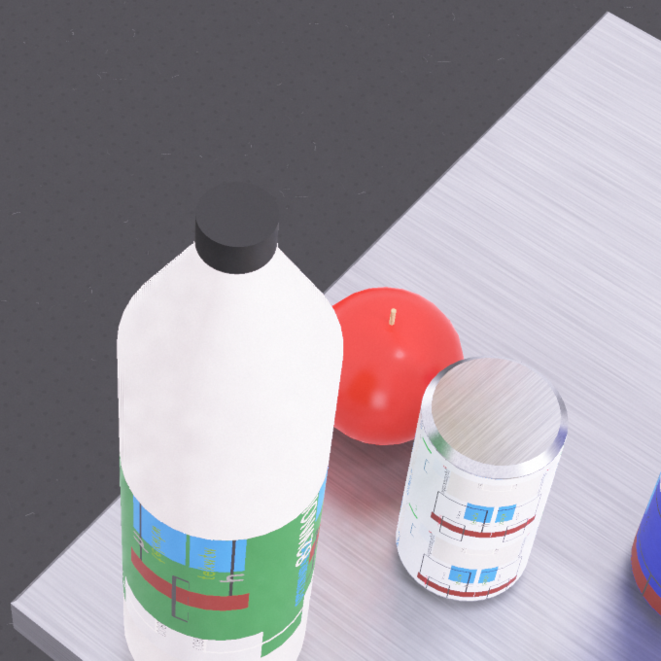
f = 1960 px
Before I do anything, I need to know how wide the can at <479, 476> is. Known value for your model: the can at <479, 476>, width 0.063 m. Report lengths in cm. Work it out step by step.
Actual span = 6.3 cm (your figure)
So the width is 6.3 cm.
